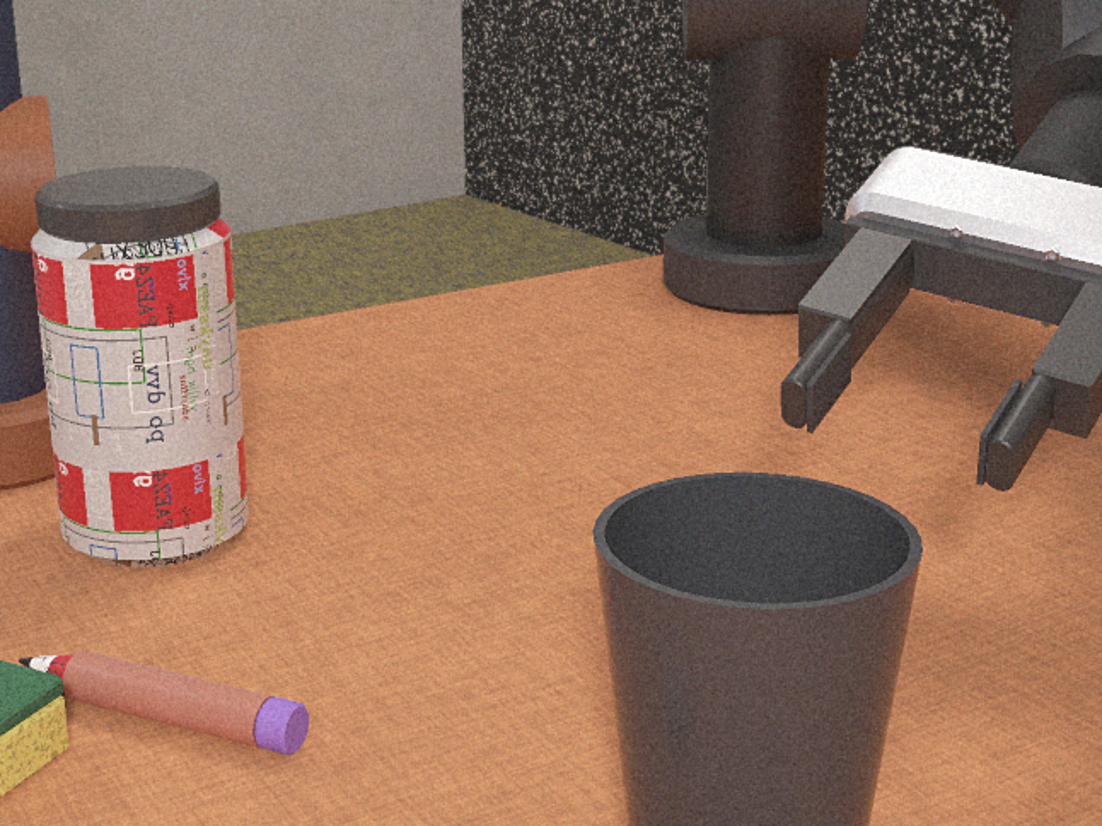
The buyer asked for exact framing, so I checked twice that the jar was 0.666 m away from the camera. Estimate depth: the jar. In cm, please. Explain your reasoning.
Distance = 66.6 cm (given)
Answer: 66.6 cm
